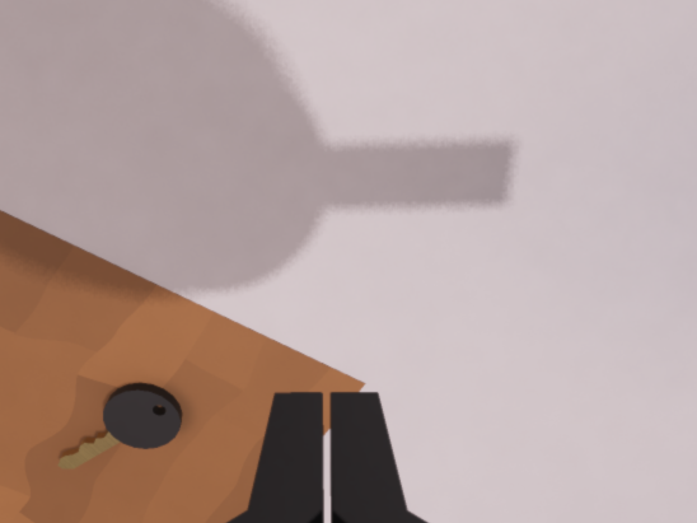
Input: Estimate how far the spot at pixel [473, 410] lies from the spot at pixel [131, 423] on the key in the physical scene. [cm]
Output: 10.4 cm
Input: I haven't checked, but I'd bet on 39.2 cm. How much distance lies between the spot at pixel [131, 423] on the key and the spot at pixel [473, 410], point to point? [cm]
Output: 10.4 cm
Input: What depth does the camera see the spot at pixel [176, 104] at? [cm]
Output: 14.7 cm
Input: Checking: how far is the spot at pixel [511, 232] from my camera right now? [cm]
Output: 16.9 cm
